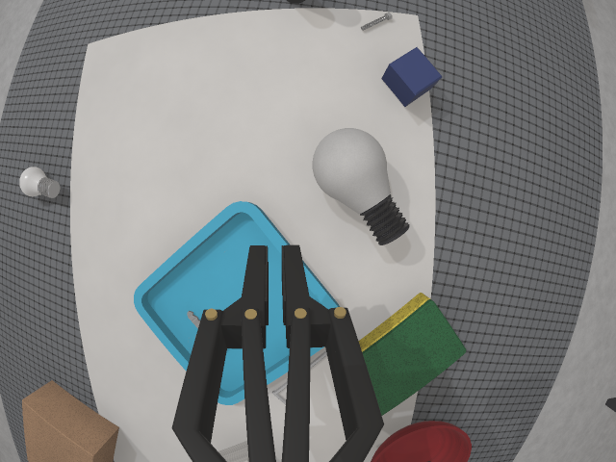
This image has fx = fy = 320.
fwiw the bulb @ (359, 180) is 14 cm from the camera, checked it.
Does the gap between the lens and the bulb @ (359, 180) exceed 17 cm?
no
